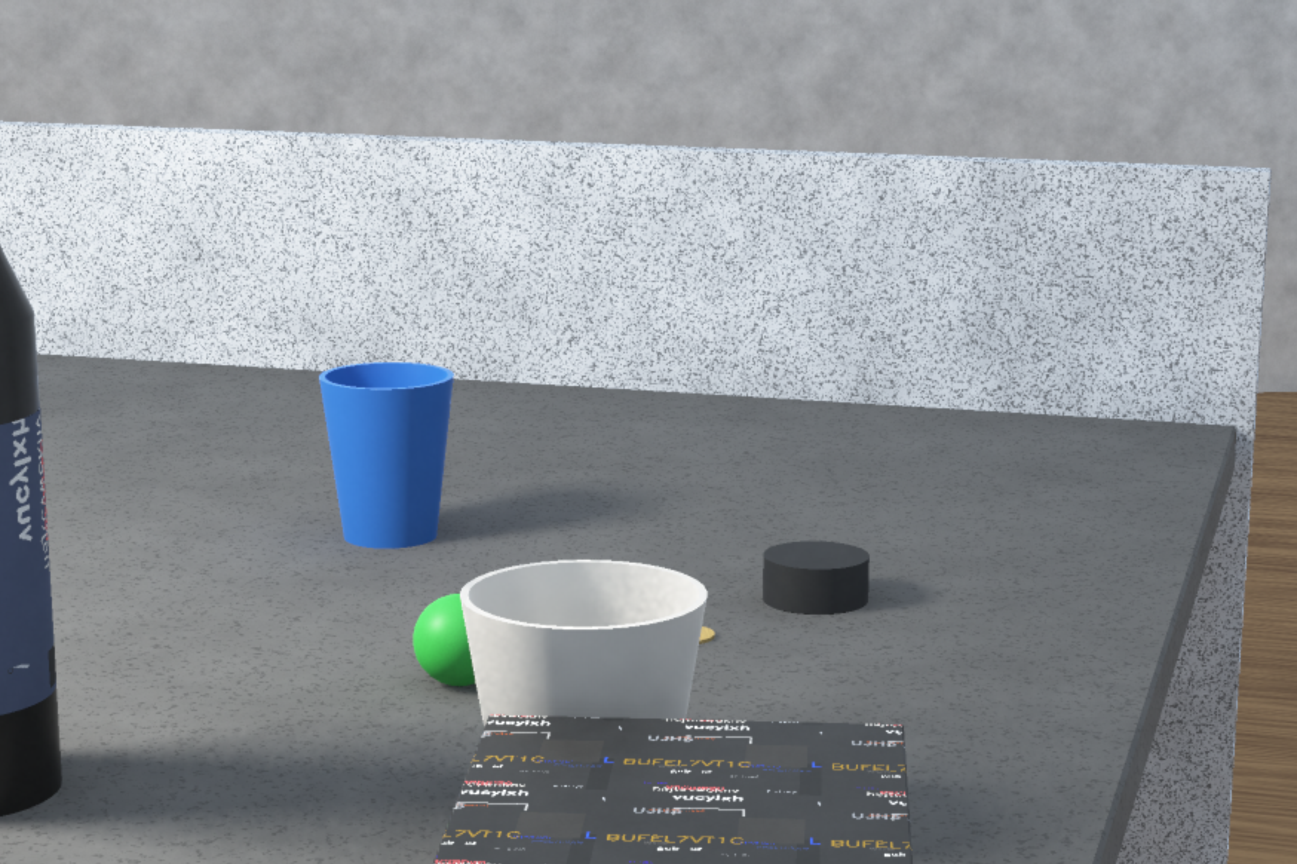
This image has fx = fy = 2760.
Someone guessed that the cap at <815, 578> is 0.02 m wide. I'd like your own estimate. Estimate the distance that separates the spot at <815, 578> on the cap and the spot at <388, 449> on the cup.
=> Roughly 0.24 m
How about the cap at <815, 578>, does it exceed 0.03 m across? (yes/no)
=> Yes
